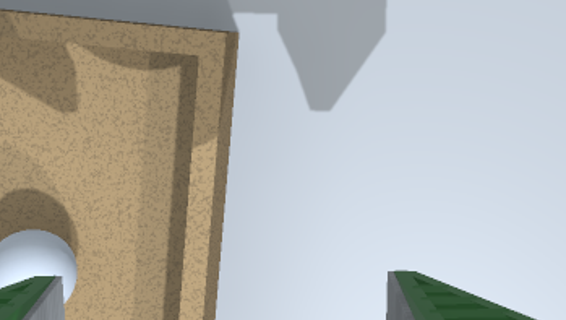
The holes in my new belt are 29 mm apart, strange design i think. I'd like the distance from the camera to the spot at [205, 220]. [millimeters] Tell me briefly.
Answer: Around 167 mm.
